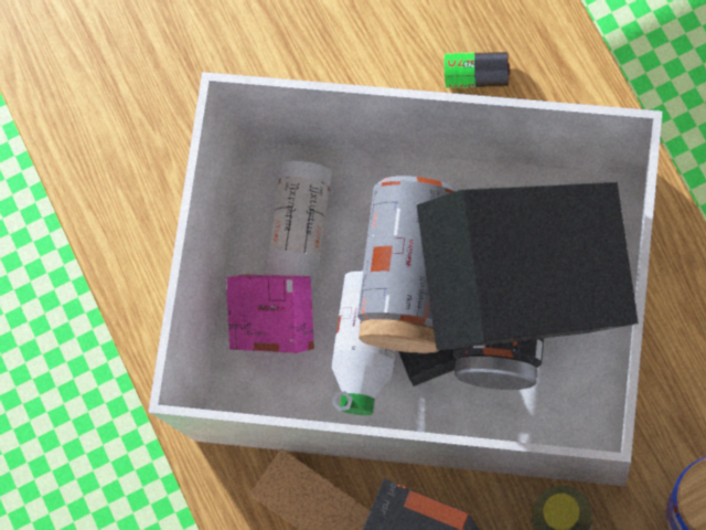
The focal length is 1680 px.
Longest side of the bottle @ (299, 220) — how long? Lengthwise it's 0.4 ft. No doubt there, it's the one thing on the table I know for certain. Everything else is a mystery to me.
0.4 ft.
